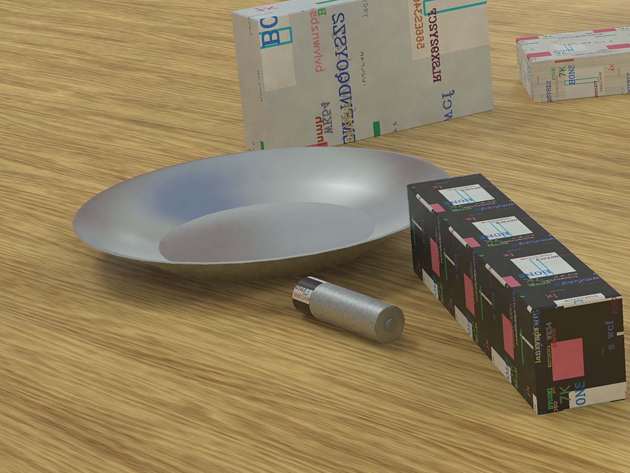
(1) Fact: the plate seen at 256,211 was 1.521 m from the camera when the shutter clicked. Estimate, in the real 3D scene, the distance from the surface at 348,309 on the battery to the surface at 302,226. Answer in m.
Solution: It comes to 0.232 m.
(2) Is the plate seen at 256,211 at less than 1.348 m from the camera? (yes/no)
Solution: no
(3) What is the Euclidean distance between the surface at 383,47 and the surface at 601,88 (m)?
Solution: Straight line: 0.22 m.
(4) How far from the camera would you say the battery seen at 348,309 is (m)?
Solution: It's 1.248 m away.
